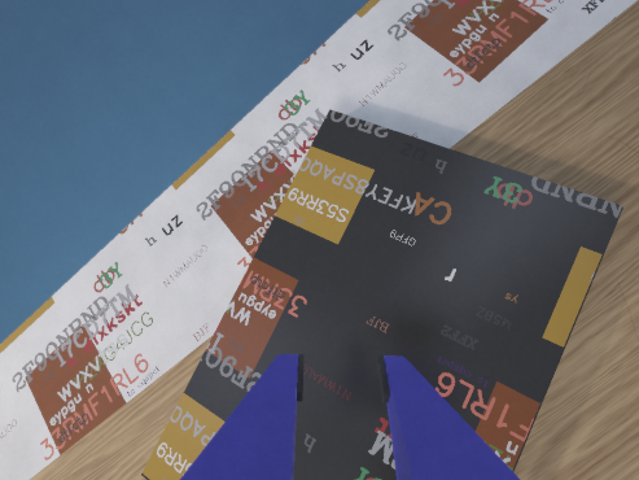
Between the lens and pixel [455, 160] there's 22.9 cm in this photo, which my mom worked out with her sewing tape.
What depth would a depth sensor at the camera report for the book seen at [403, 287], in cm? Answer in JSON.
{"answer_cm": 21.9}
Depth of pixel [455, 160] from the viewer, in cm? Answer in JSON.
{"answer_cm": 22.9}
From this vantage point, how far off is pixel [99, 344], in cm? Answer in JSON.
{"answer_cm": 27}
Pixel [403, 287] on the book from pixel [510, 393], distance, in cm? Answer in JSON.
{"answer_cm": 7.6}
